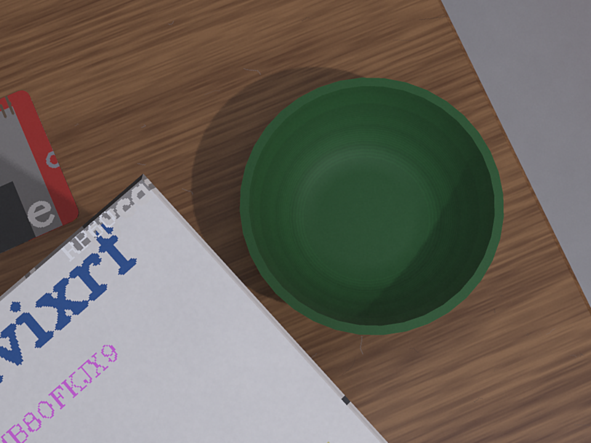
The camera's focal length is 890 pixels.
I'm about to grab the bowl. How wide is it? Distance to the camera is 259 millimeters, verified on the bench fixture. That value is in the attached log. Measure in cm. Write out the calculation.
Distance from the camera ≈ 25.9 cm (your figure)
Endpoints: (240, 202), (503, 210)
Size in the image = sqrt((503 - 240)^2 + (210 - 202)^2) = 263 px
True size = distance from the camera * size in the image / focal length = 25.9 * 263 / 890 = 7.7 cm
